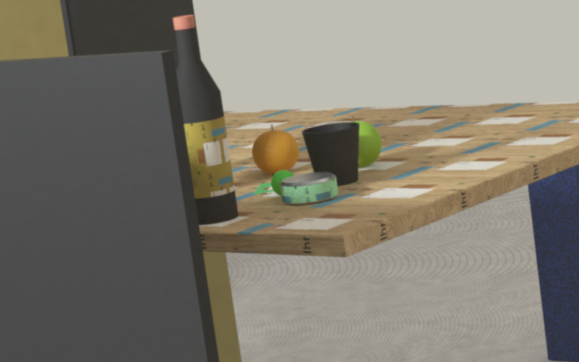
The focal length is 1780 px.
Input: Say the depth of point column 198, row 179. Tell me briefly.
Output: Depth: 2.57m.
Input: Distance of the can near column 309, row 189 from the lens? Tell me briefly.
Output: 2.62m, roughly.
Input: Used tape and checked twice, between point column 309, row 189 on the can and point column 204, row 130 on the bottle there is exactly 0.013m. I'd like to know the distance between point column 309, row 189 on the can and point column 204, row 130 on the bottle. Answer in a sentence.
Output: I think there's been a mix-up: it looks like 0.18m, not 0.013m.
